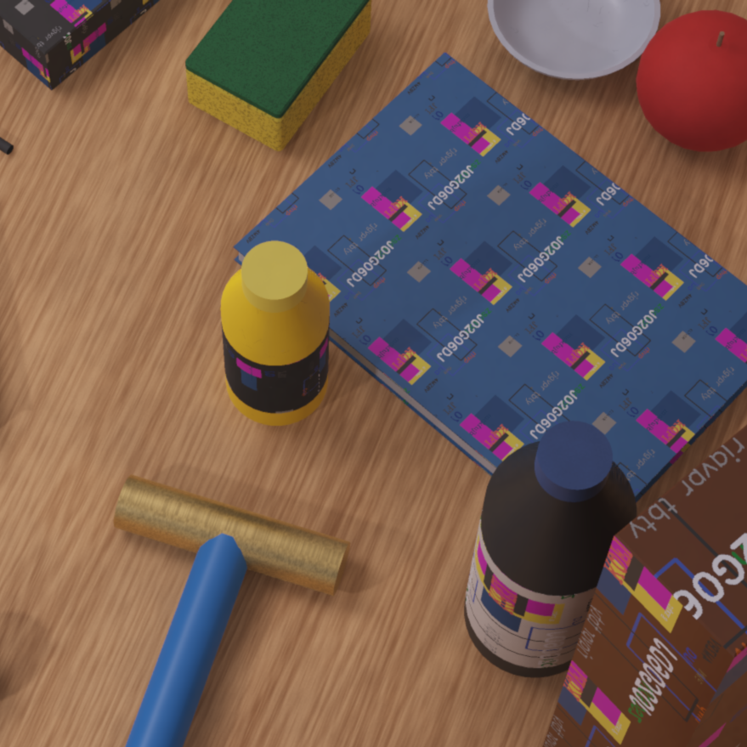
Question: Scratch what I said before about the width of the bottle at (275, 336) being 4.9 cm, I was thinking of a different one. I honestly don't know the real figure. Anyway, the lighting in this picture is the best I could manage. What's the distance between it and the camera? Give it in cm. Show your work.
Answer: Physical size ≈ 4.9 cm
Opposite edges: (222, 333), (328, 333)
Apparent size = 328 - 222 = 106 px
Focal length ≈ 2290 px
Depth = focal length * physical size / apparent size = 2290 * 4.9 / 106 = 105.9 cm
